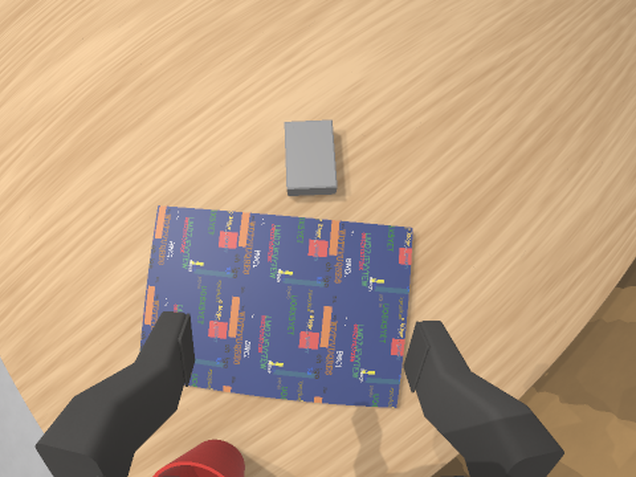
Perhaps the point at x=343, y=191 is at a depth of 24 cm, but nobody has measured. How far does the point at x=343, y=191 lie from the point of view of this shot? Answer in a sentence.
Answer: The depth of the point at x=343, y=191 is 39 cm.
